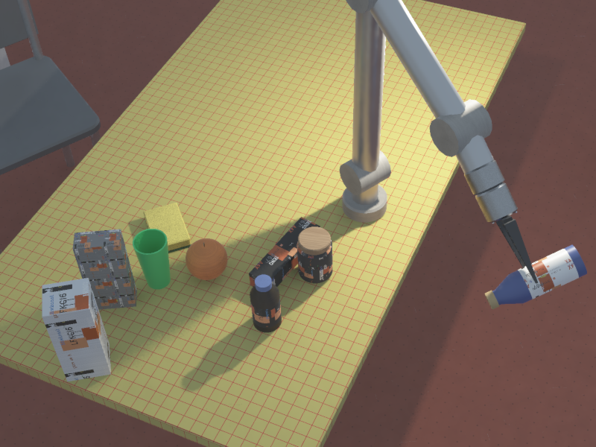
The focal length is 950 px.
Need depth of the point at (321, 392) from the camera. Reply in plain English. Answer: Looks like 5.4 feet.
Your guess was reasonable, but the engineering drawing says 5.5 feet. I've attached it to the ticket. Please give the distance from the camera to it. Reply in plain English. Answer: No need to estimate: it's 5.5 feet.
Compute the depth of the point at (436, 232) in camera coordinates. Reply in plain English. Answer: The camera is 9.9 feet from the point at (436, 232).
